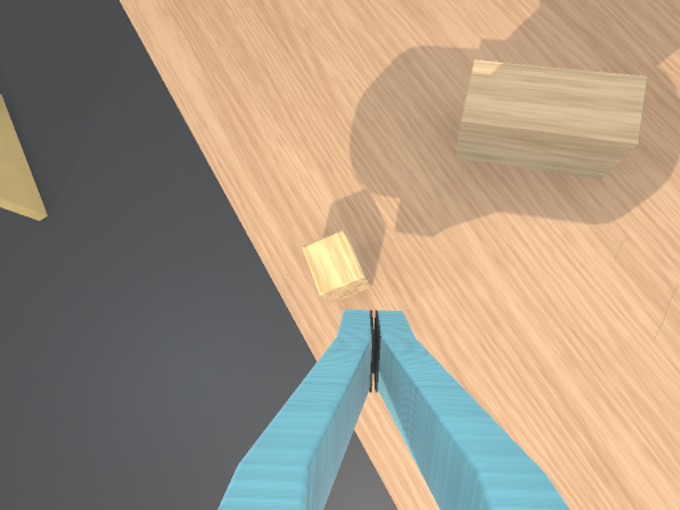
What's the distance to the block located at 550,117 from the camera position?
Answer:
19.2 centimetres
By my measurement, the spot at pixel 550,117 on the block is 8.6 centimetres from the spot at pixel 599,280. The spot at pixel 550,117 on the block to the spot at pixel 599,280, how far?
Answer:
8.6 centimetres
